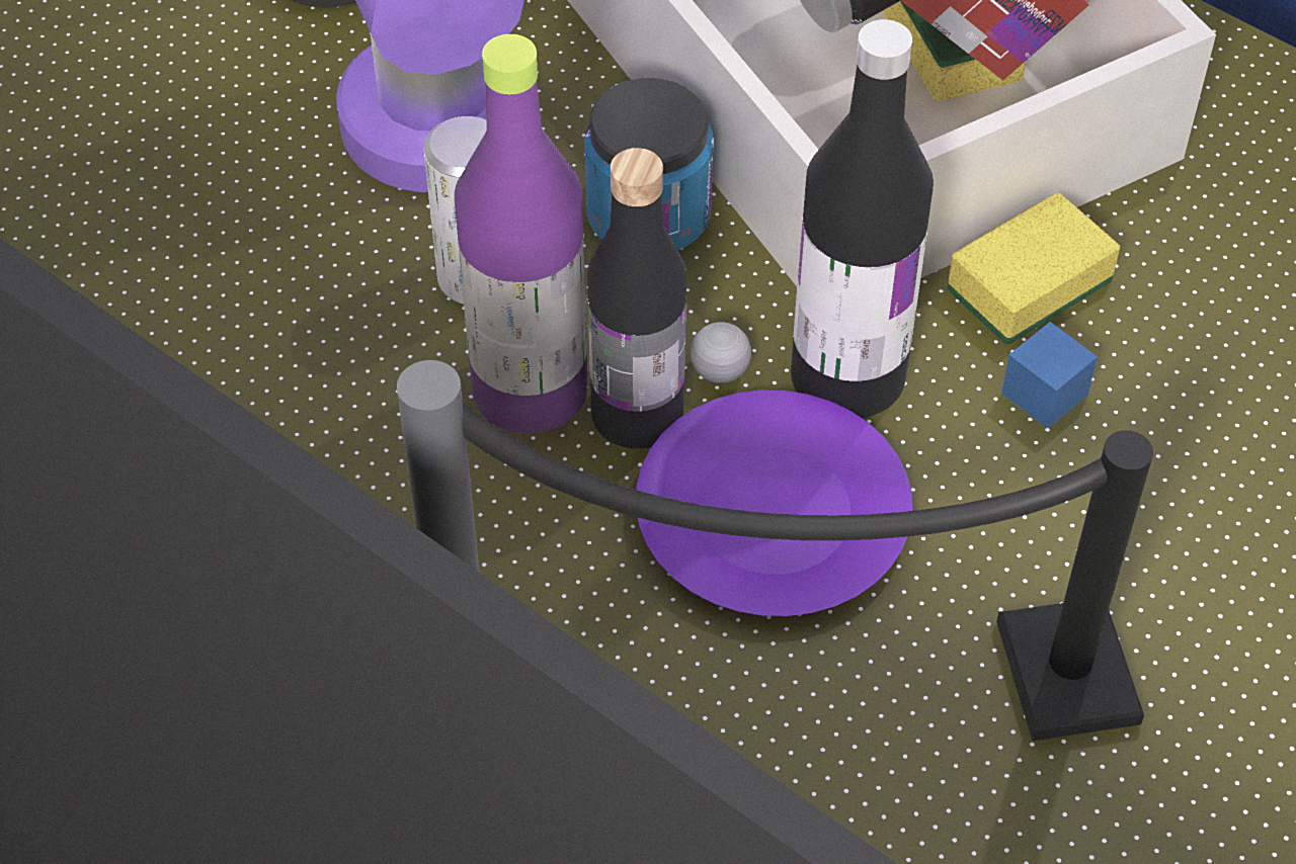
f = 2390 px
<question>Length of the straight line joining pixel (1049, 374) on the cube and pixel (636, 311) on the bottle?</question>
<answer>0.28 metres</answer>
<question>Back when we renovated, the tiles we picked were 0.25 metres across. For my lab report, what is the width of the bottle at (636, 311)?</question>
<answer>0.06 metres</answer>
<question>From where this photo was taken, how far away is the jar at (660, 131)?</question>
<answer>1.57 metres</answer>
